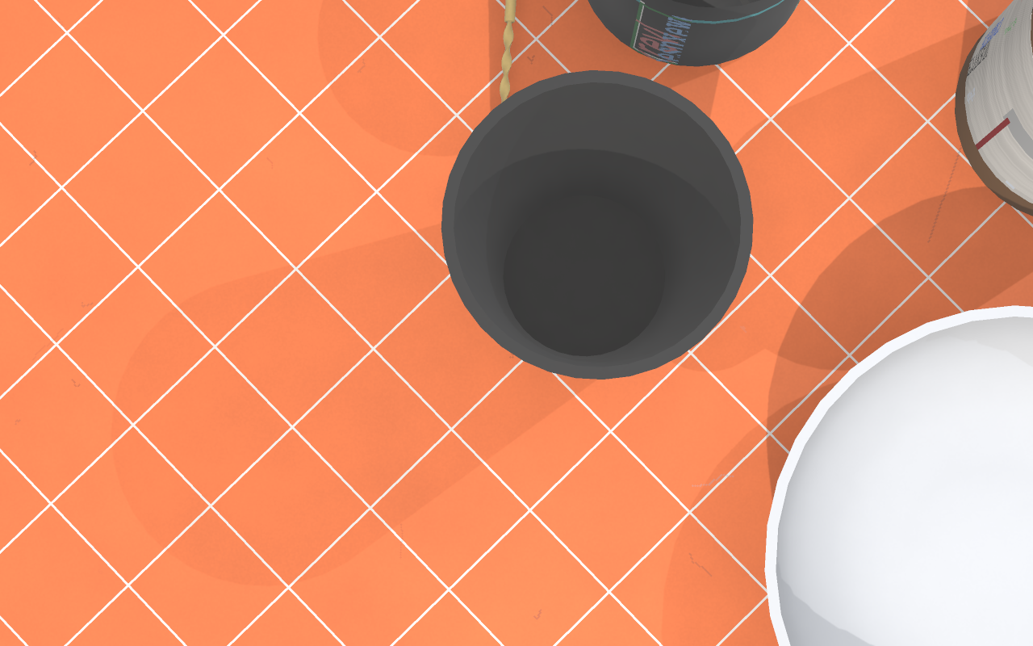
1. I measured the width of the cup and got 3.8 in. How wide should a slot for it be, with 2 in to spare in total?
5.8 in
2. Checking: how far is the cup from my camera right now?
32.3 in
